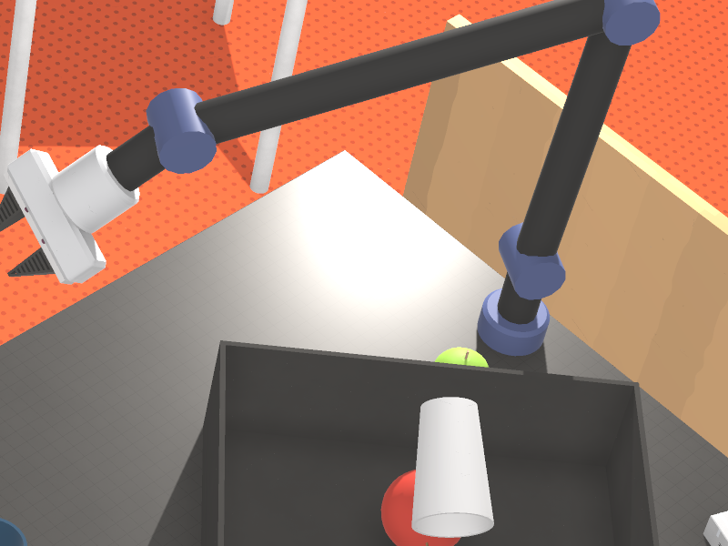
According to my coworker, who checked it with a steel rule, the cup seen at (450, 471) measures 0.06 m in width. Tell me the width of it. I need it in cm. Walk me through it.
Actual size = 6.0 cm (as stated)
There's nothing to calculate: the width is 6.0 cm.
